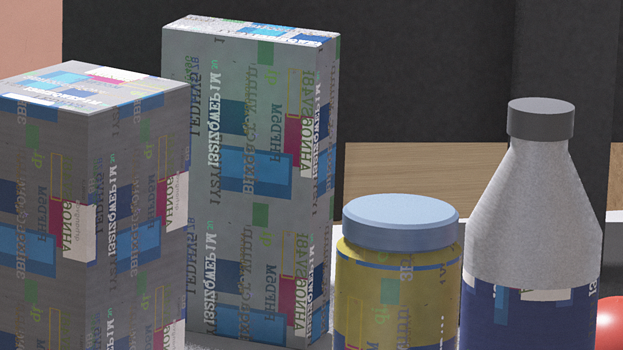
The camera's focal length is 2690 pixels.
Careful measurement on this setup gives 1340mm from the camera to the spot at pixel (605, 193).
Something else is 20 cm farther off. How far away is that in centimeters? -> 154 cm
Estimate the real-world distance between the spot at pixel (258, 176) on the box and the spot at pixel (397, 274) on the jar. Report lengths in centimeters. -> 13.6 cm
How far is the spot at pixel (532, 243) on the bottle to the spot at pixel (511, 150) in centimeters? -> 3.9 cm
